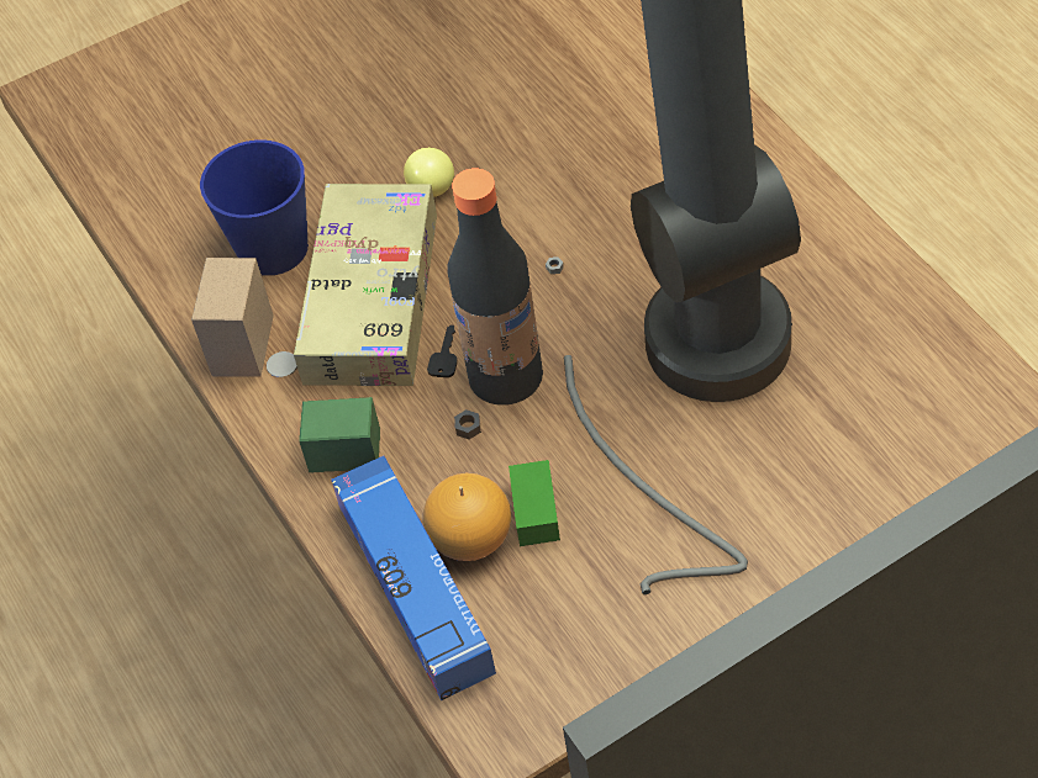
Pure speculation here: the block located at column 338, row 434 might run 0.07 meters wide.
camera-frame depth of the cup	1.69 meters
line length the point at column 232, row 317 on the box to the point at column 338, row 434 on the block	0.13 meters
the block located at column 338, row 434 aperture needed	0.06 meters
